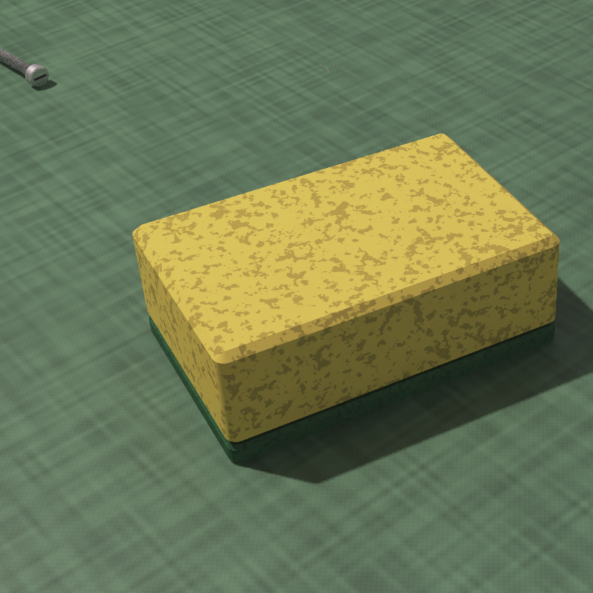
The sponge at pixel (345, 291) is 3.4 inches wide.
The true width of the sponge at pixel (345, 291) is 3.4 inches.
